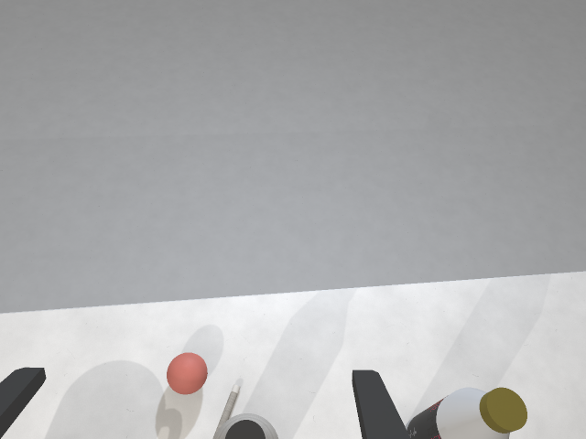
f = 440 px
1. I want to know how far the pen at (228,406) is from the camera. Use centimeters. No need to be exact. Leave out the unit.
47
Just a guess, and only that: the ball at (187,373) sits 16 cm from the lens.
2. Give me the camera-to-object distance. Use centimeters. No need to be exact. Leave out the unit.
46
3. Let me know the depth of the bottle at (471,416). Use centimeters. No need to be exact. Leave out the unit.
35
